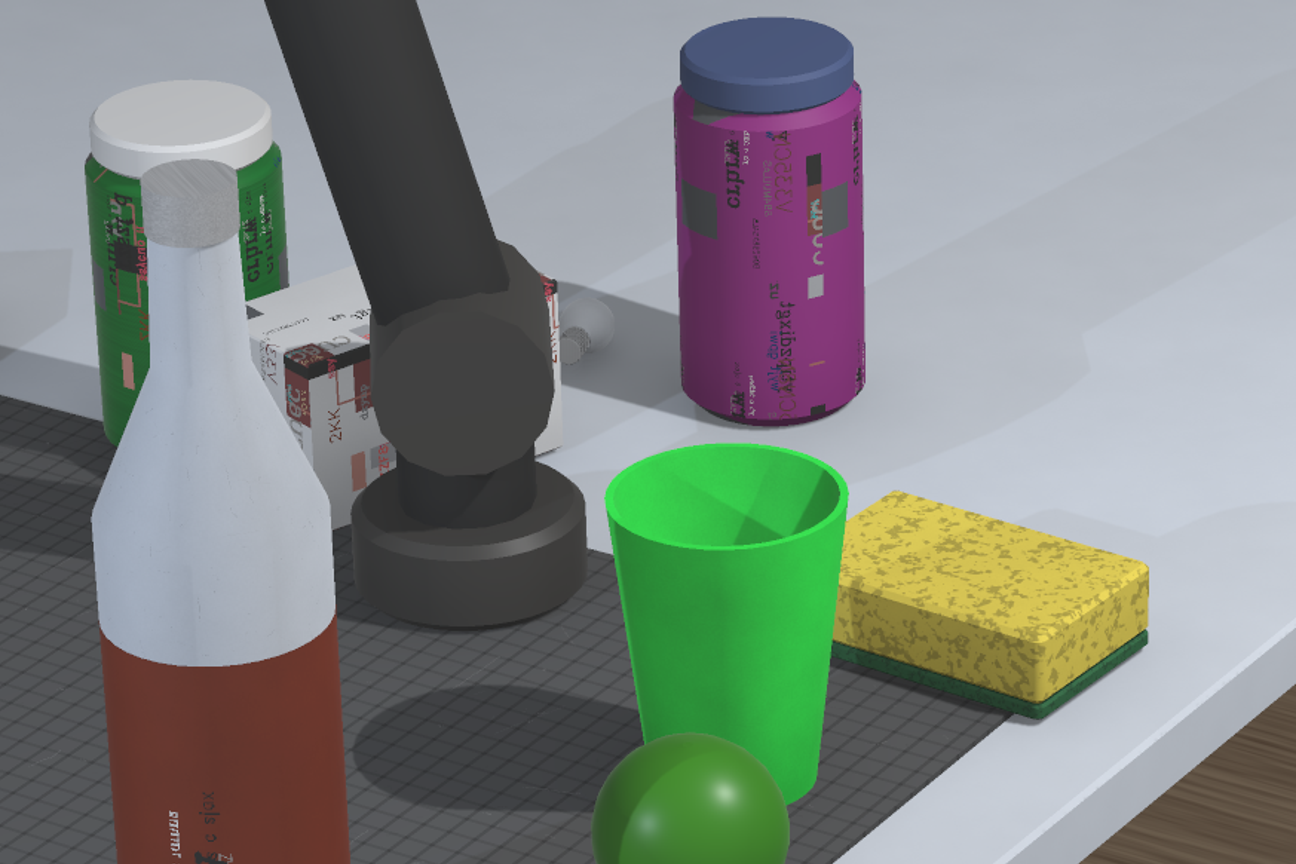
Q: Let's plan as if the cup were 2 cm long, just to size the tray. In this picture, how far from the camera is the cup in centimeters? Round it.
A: Around 213 cm.
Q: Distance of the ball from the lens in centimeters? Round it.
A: It's about 207 cm away.
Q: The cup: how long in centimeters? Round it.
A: Somewhere around 11 cm.
